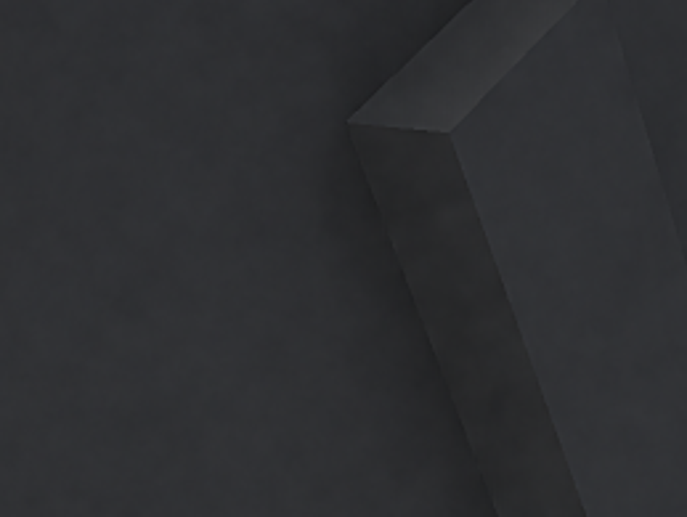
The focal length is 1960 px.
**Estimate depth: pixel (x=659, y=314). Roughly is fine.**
I'd say 42 centimetres.

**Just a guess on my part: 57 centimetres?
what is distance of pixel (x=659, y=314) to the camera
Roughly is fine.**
Roughly 42 centimetres from the viewpoint.

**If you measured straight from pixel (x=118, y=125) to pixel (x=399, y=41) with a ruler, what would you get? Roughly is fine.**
Estimated: 7 centimetres.

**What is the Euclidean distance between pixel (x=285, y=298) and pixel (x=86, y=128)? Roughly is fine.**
6 centimetres or so.

